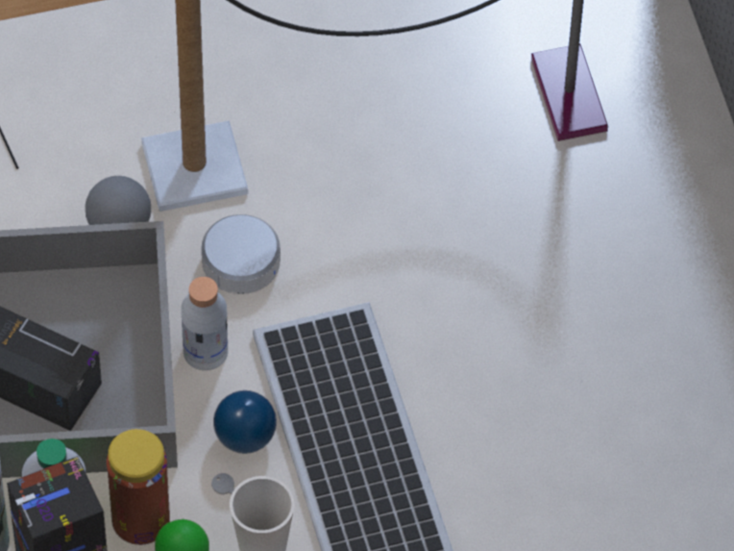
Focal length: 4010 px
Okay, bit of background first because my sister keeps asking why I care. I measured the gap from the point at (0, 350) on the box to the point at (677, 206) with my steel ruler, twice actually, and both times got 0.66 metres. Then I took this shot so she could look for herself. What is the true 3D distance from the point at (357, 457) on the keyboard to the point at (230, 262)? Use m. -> Approx. 0.23 m.
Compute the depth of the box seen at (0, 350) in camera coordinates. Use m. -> Approx. 3.63 m.
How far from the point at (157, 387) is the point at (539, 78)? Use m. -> Approx. 0.49 m.
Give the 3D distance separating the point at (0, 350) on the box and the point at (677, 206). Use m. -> 0.66 m.
